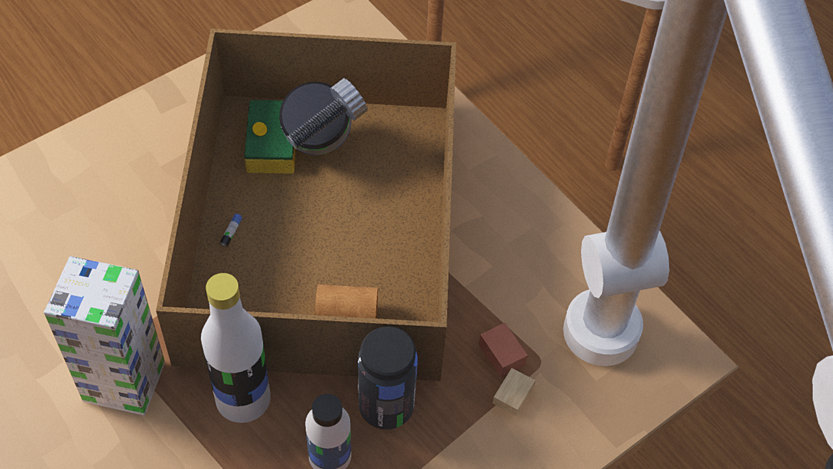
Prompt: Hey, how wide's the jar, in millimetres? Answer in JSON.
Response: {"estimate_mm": 58}

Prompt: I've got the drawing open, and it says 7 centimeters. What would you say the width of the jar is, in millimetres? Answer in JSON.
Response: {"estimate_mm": 70}

